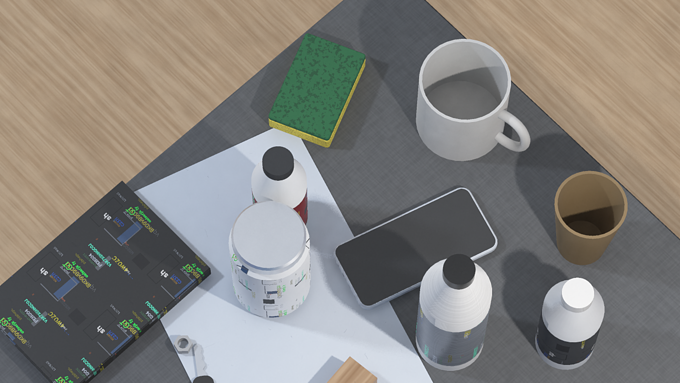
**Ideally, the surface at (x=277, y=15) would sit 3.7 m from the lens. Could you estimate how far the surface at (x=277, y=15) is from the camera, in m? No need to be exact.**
It's roughly 3.3 m from the lens.

